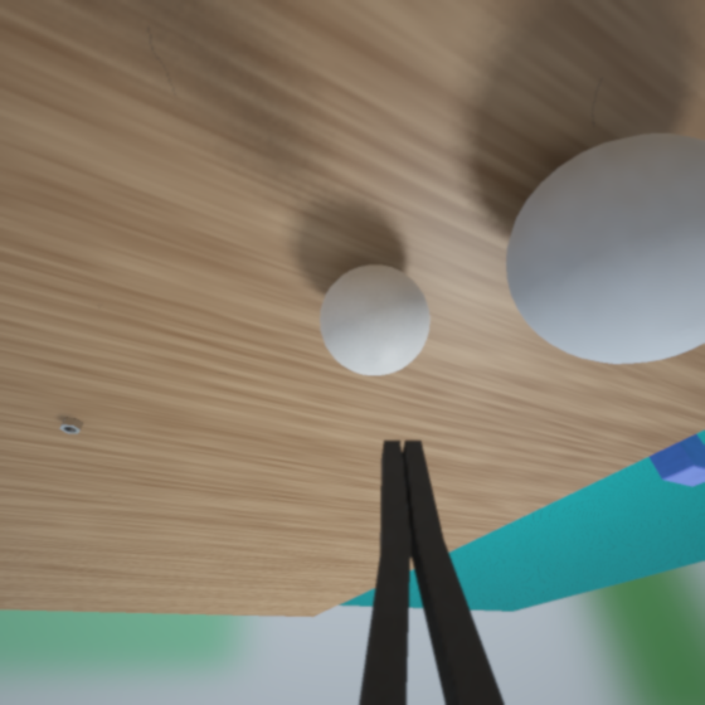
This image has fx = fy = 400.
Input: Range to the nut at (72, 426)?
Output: Approx. 23.2 cm
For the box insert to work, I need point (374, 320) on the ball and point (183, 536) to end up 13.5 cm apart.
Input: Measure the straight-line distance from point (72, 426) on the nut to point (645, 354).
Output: Approx. 27.5 cm
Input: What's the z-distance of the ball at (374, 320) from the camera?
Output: Approx. 13.6 cm
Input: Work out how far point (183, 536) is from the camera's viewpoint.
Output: Approx. 39.8 cm
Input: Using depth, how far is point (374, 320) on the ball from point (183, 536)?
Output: Approx. 37 cm
